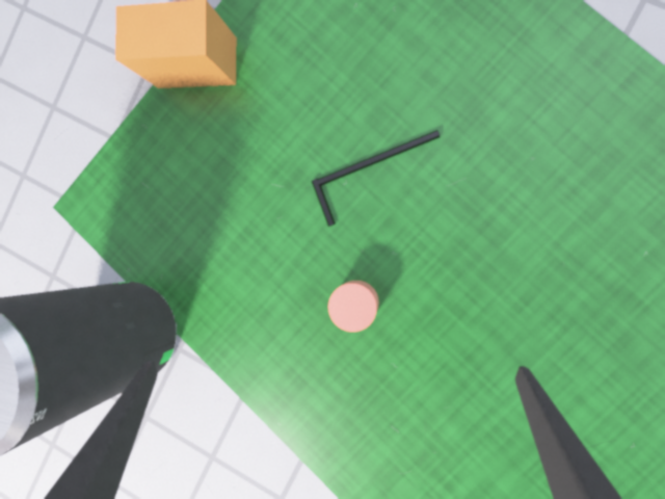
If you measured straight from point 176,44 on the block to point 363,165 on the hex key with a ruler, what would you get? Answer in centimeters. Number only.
12.3
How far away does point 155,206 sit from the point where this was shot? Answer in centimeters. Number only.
29.8
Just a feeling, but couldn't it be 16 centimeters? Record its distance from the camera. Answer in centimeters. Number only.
29.8
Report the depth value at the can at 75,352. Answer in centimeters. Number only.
20.2
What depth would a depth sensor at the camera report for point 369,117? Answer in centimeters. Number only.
27.6
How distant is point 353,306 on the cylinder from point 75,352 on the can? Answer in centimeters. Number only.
13.8
